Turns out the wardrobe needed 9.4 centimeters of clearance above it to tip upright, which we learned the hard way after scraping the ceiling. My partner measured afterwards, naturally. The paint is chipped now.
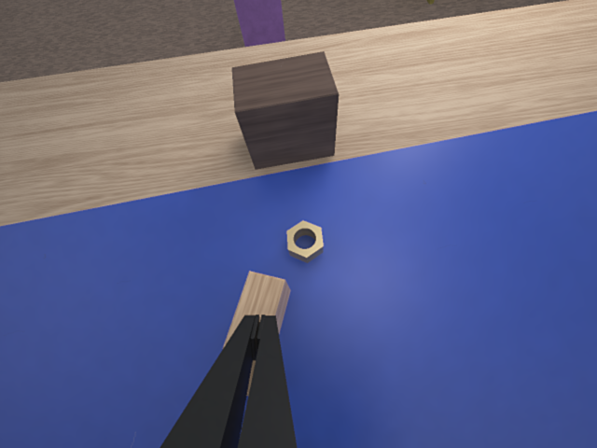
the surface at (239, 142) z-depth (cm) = 25.4
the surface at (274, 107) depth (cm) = 18.1
